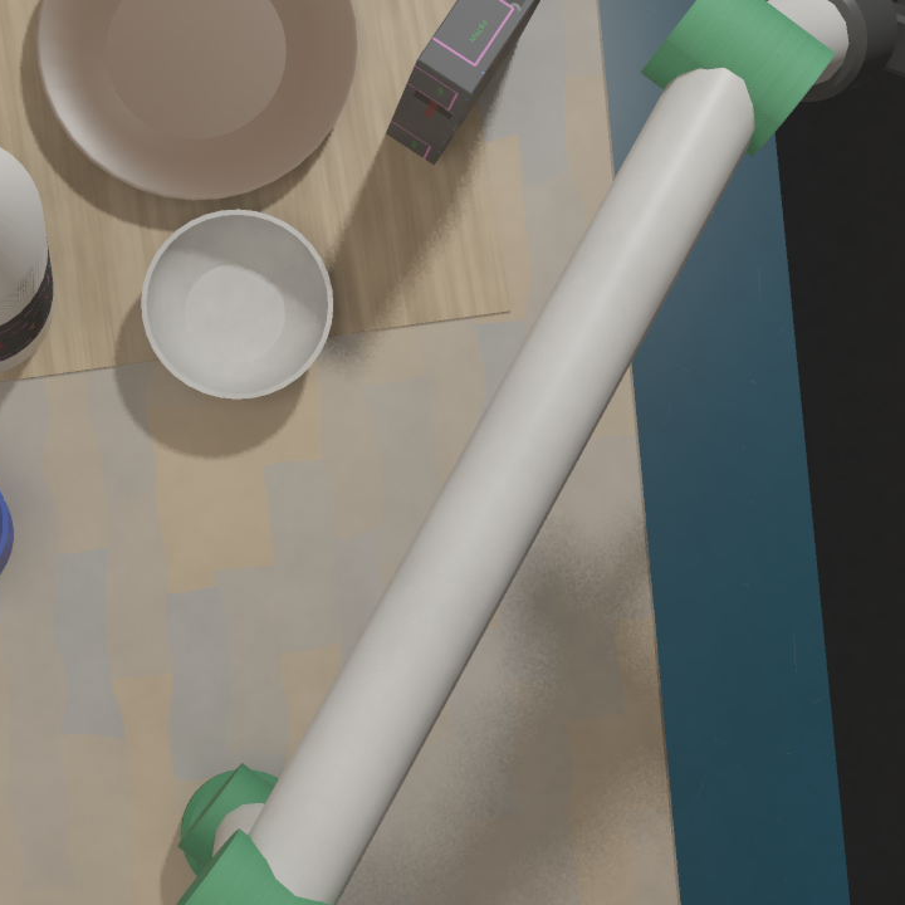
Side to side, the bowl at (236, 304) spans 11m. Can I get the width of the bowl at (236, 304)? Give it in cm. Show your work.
11m can't be right, so I'll go by the picture.
Distance from the camera ≈ 153.3 cm
Endpoints: (152, 346), (322, 261)
Size in the image = sqrt((322 - 152)^2 + (346 - 261)^2) = 190 px
Focal length ≈ 2680 px
Real size = distance from the camera * size in the image / focal length = 153.3 * 190 / 2680 = 10.9 cm
